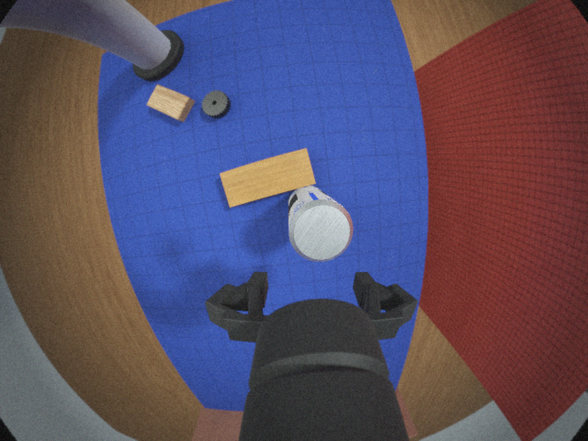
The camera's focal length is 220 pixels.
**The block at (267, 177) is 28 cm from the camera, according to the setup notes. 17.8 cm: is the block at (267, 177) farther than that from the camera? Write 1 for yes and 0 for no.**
1

